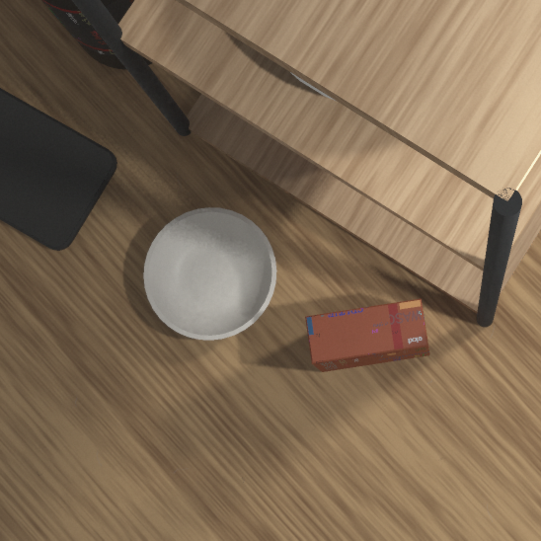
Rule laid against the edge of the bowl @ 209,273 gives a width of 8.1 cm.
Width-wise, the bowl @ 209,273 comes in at 8.1 cm.
